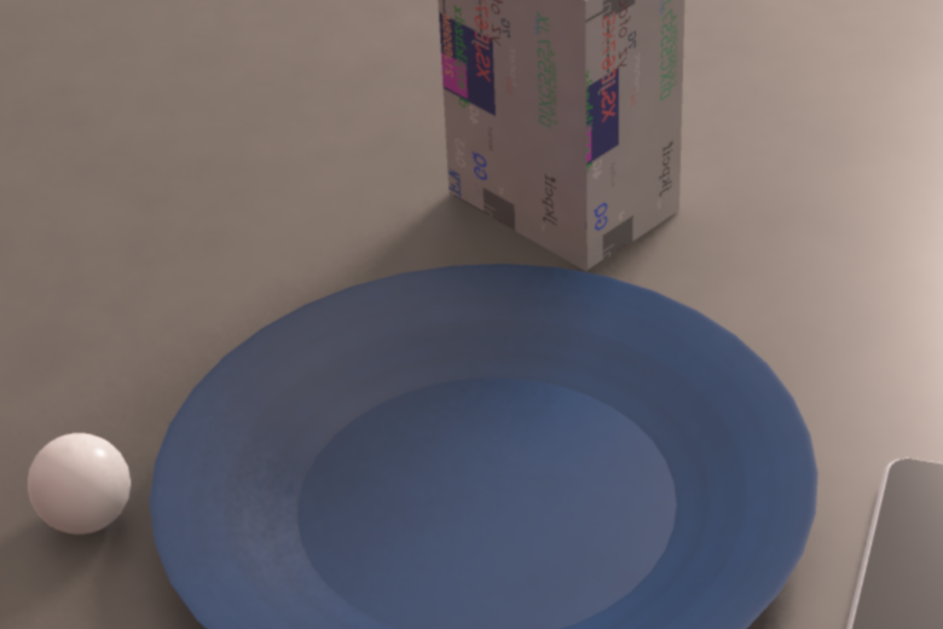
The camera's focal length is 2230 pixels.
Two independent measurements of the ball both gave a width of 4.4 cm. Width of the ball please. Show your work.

True size = 4.4 cm (from the question)
Answer: 4.4 cm
